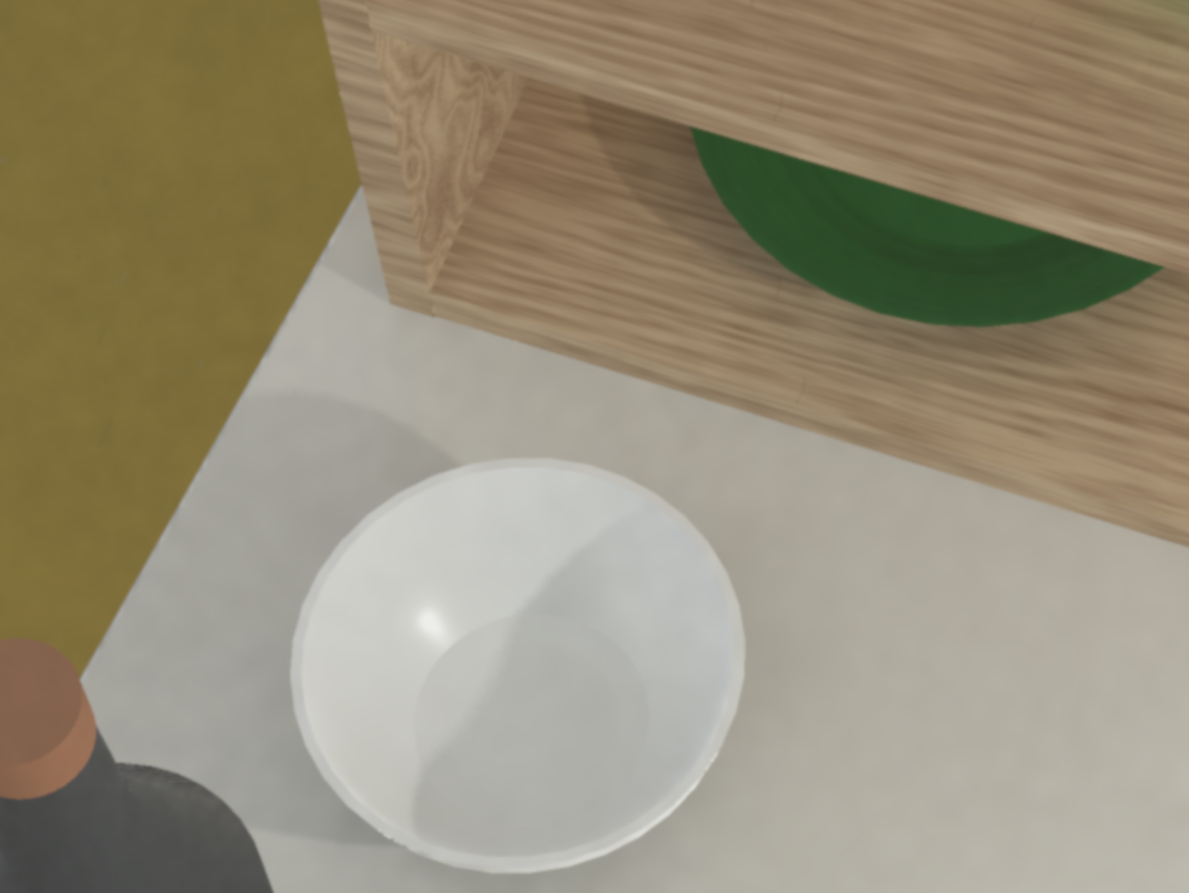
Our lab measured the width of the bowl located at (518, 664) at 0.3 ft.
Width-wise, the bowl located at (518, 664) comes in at 0.3 ft.
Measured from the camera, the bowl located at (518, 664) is 3.2 ft away.
